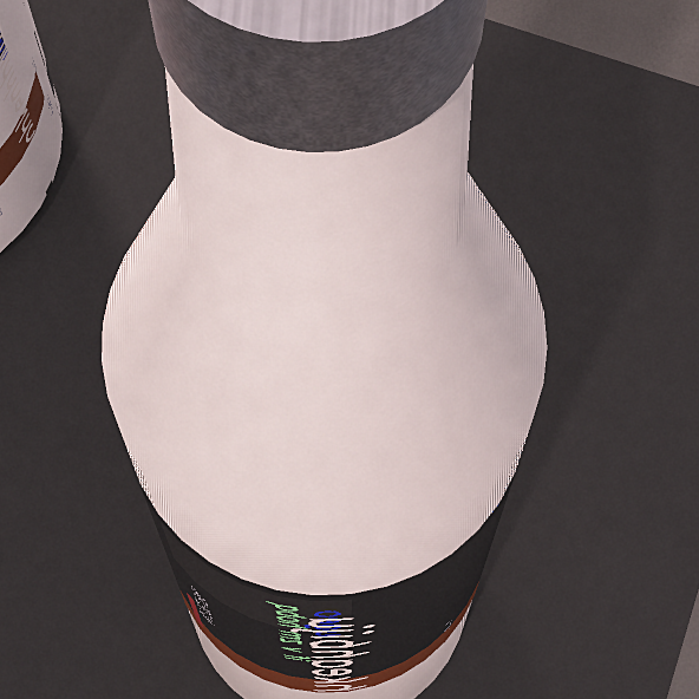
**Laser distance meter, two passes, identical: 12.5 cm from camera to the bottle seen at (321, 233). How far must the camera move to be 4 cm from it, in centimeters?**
8.5 cm

